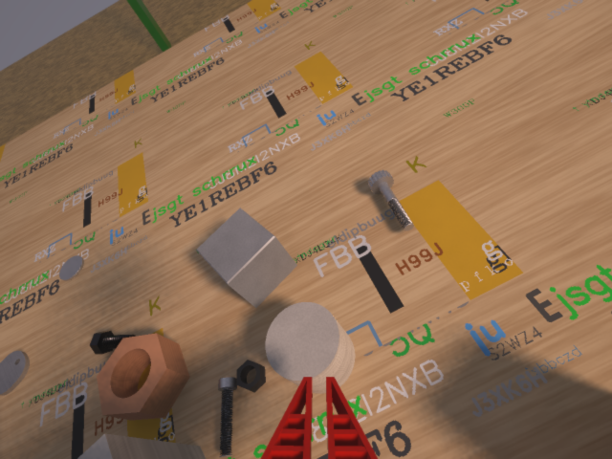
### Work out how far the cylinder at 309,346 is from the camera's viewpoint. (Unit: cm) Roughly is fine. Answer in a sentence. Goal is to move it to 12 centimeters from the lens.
The camera depth at the cylinder at 309,346 is 16 centimeters.

